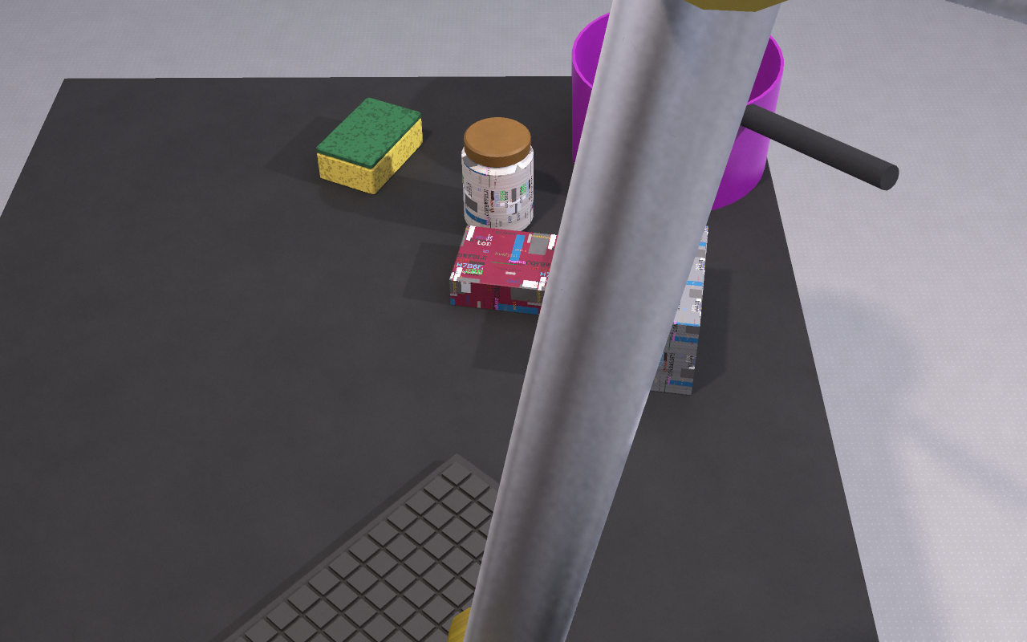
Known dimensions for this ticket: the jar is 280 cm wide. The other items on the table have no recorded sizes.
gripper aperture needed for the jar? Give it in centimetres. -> About 6.4 cm, going by the photo. Is 280 cm a typo?
